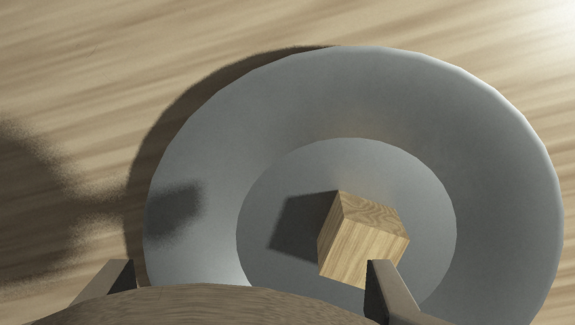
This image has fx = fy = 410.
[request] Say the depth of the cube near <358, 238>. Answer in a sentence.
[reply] The depth is 6.8 inches.
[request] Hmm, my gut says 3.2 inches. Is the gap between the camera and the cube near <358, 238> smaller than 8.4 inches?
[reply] Yes
